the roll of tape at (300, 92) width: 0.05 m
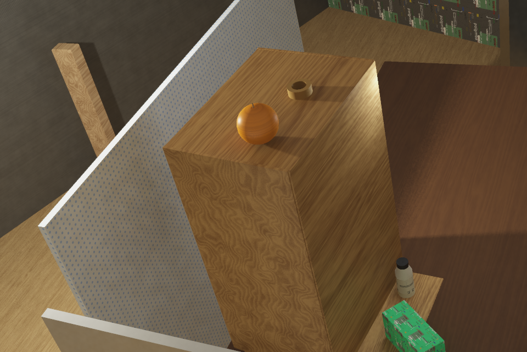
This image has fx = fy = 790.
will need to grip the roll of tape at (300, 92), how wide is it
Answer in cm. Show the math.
Actual size ≈ 5.0 cm, as given
So the width is 5.0 cm.
